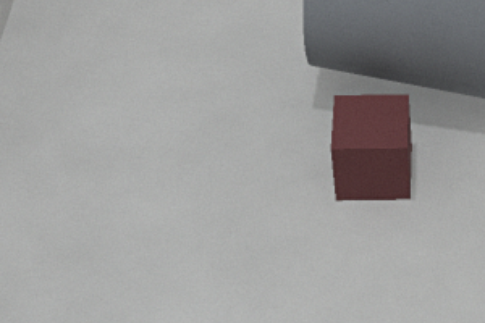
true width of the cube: 1.4 inches
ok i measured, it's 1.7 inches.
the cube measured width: 1.7 inches
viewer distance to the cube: 50.1 inches
